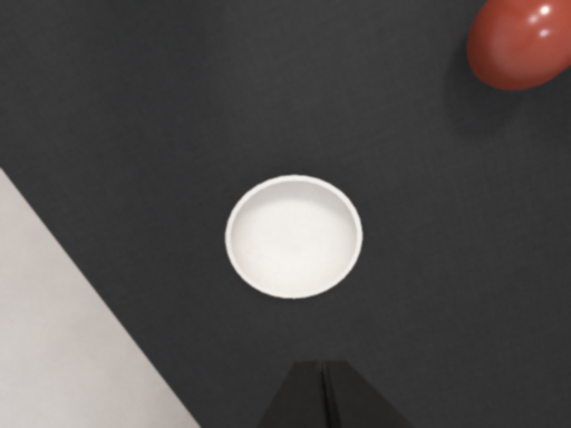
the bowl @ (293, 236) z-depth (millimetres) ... 260
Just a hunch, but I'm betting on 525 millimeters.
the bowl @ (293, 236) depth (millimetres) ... 260
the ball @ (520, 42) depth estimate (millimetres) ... 170
